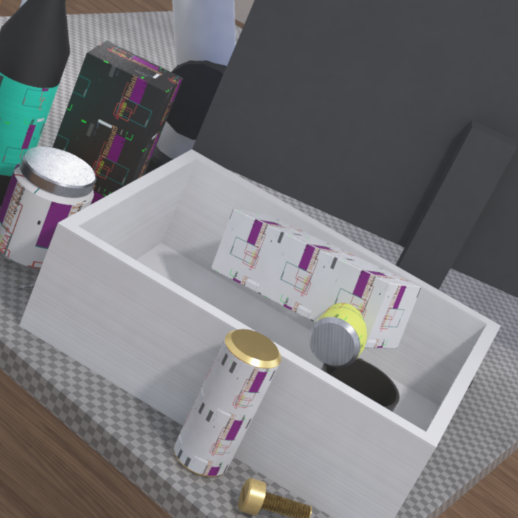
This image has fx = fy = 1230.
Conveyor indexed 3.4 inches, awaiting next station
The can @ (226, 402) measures 2 inches across.
